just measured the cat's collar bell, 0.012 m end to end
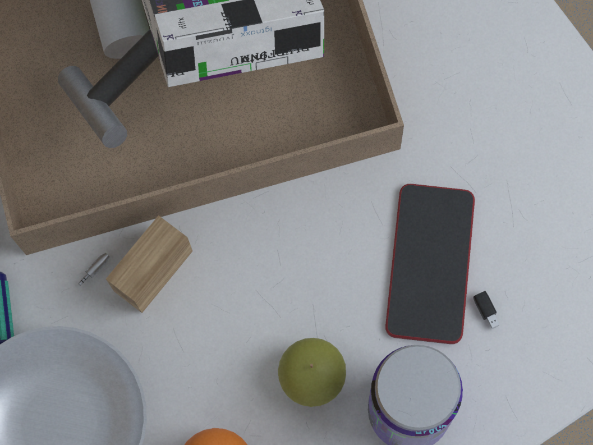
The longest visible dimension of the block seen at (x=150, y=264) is 0.08 m.
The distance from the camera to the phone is 1.43 m.
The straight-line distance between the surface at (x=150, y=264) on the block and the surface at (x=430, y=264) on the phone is 0.28 m.
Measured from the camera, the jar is 1.25 m away.
